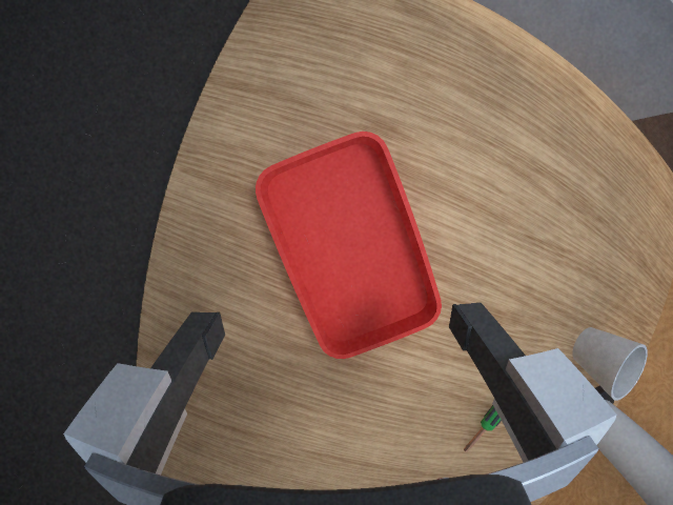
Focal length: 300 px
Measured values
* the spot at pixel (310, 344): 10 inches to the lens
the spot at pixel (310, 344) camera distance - 10 inches
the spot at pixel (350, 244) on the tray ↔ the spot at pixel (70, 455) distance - 12.6 inches
